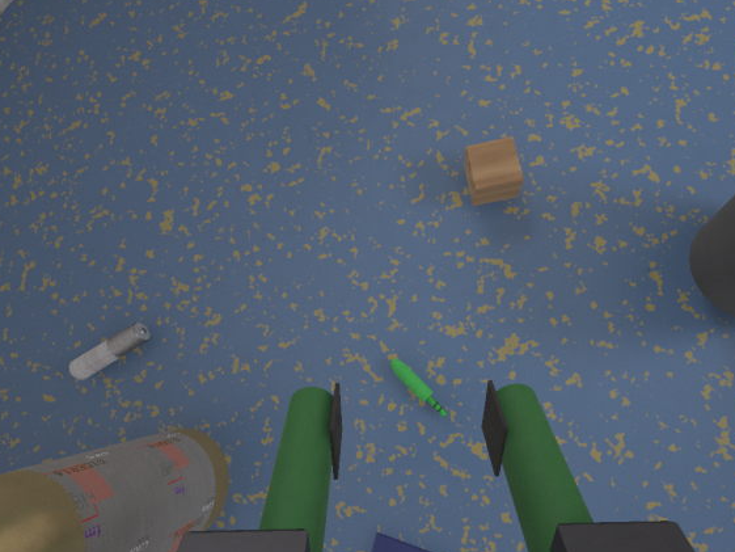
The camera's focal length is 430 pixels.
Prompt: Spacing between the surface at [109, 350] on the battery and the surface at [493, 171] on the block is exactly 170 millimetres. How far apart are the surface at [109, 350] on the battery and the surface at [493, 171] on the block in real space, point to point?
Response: 170 millimetres

